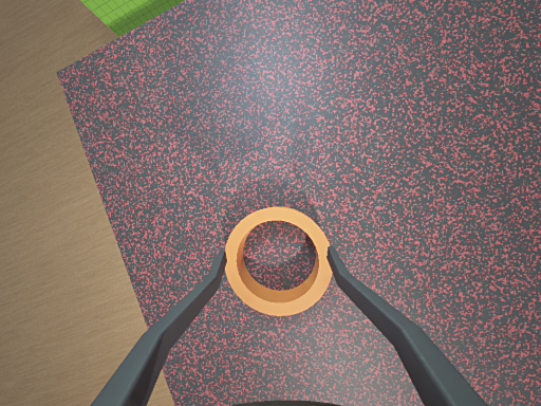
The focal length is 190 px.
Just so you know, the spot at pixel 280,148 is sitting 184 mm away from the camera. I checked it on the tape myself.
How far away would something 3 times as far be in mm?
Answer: 552 mm
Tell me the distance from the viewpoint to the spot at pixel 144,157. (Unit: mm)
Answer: 202 mm
